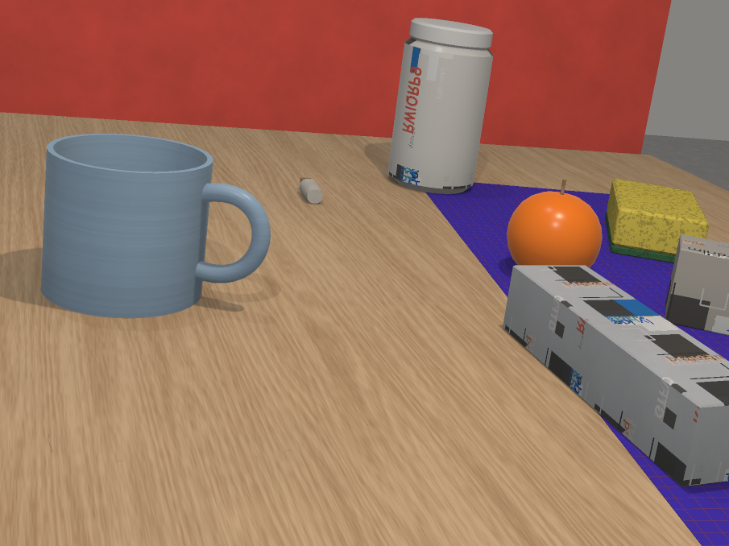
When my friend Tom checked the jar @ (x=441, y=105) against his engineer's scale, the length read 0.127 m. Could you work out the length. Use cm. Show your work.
Real size = 12.7 cm (from the question)
There's nothing to calculate: the length is 12.7 cm.
